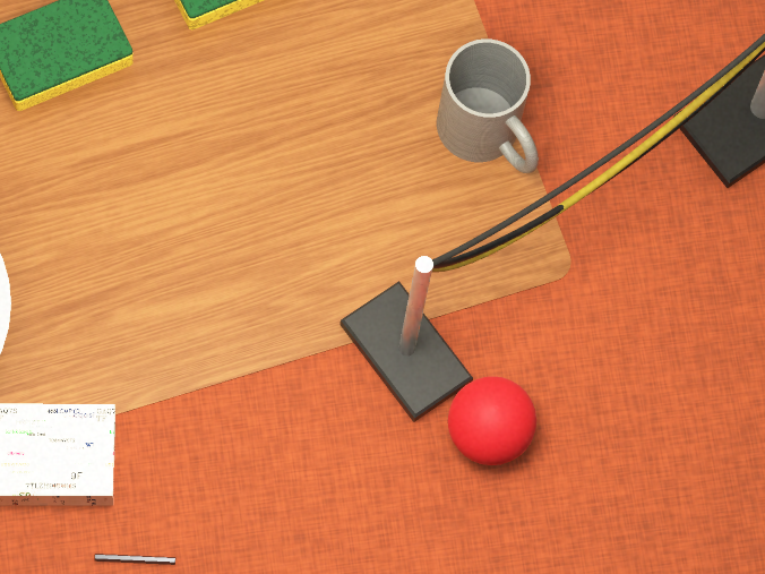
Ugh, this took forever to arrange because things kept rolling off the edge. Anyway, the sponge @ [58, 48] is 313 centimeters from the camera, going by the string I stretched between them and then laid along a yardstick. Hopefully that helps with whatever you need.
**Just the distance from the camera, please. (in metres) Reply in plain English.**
Based on your figure, 3.13 meters.

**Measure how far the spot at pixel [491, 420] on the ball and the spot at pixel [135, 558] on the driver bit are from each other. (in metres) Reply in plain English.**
It comes to 0.36 meters.

